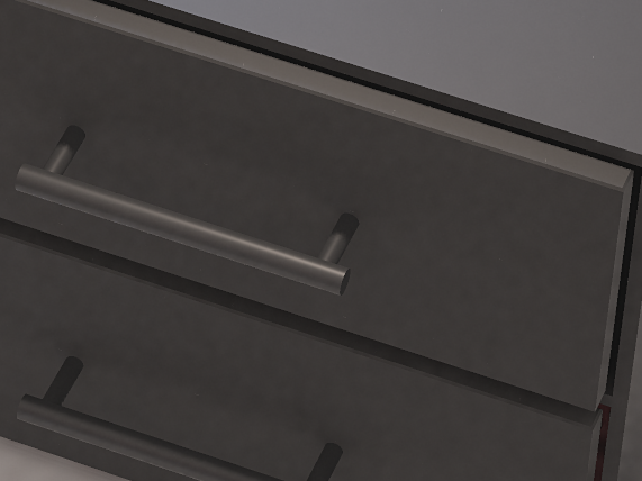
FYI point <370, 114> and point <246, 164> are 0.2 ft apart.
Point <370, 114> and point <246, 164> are 0.2 ft apart.
